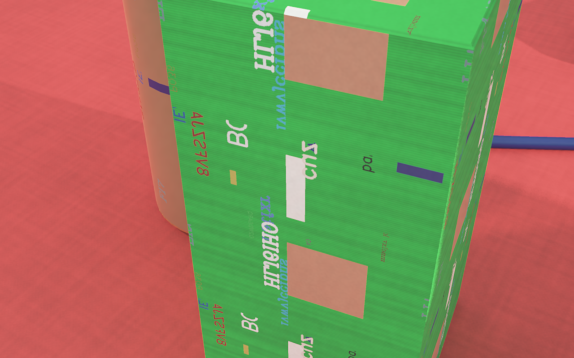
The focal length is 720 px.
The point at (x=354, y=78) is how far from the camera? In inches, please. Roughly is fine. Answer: Approx. 5 in
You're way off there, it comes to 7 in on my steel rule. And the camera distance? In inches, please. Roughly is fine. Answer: 7 in
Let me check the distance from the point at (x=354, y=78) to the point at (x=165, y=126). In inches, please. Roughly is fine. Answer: Approx. 8 in
